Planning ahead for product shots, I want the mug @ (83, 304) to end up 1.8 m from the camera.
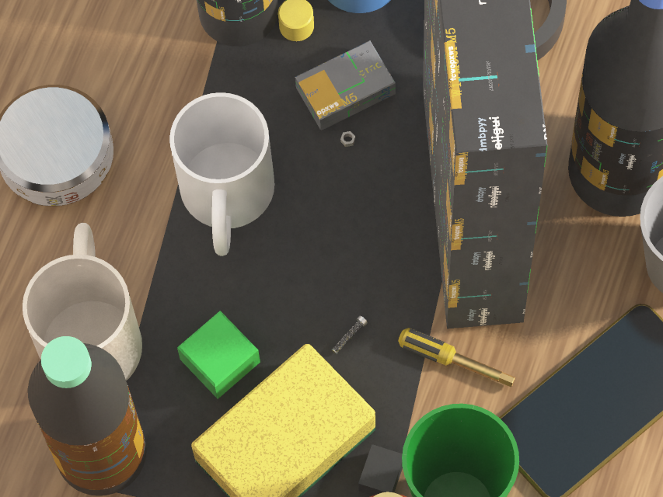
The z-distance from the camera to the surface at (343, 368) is 1.76 m.
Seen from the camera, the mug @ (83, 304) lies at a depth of 1.78 m.
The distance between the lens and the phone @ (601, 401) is 1.74 m.
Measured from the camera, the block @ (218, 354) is 1.73 m away.
